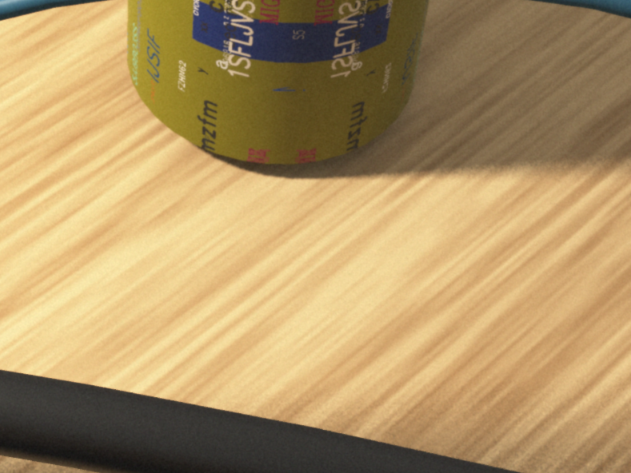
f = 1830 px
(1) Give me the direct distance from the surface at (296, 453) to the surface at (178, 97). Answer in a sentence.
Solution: Between the surface at (296, 453) and the surface at (178, 97), the distance is 10.6 inches.
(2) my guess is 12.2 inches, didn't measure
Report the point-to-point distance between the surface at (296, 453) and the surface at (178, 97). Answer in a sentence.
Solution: Going straight from the surface at (296, 453) to the surface at (178, 97) covers 10.6 inches.
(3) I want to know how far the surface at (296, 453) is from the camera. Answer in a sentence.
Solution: The camera is separated from the surface at (296, 453) by 7.6 inches.
